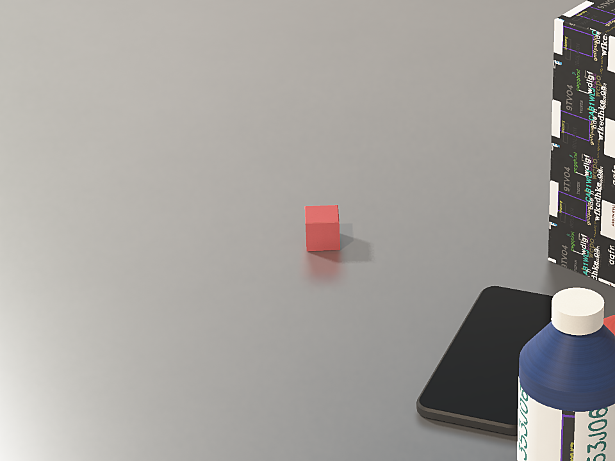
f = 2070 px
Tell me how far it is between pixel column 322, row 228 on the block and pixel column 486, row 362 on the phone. 19.1 centimeters
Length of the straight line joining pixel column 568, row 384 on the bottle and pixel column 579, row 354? 1.8 centimeters
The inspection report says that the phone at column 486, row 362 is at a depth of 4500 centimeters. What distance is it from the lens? Roughly 136.2 centimeters. The 4500 centimeters figure must have the wrong number or unit.
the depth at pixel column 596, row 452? 120.9 centimeters
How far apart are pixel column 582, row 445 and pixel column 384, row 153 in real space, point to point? 47 centimeters
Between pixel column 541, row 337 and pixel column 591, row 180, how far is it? 24.2 centimeters
